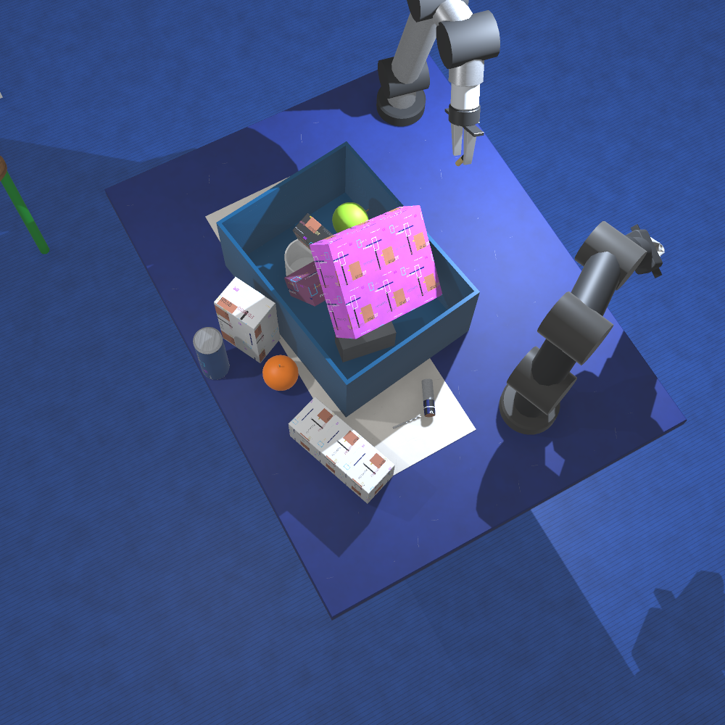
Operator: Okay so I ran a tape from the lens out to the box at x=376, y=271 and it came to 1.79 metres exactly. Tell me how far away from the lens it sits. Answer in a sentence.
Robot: It's 1.79 metres, as stated.
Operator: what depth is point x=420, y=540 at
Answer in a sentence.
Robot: The depth is 1.83 metres.
